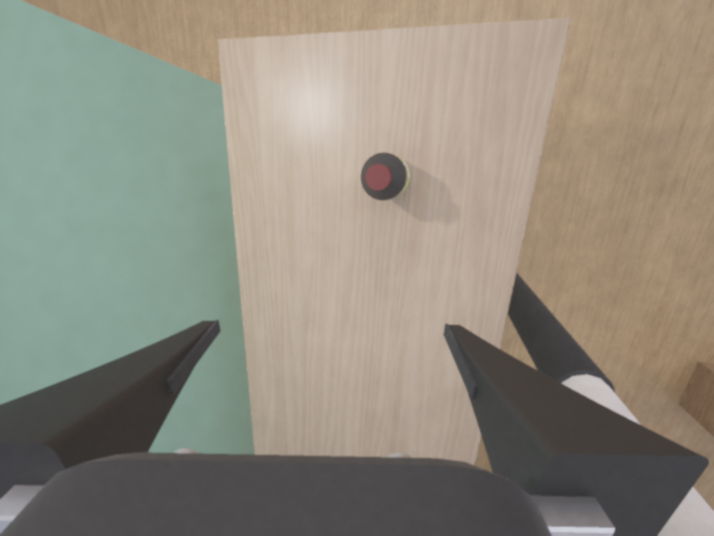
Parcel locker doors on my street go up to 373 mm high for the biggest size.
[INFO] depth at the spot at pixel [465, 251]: 487 mm
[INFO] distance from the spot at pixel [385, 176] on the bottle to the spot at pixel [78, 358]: 617 mm
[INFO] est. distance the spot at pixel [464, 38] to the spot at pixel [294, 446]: 853 mm
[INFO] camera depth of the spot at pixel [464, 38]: 405 mm
